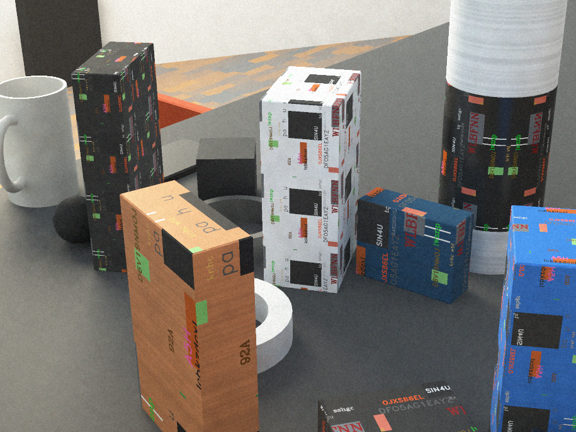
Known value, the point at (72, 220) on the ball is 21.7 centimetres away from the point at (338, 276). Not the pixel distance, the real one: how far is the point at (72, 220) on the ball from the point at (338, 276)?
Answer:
21.7 centimetres
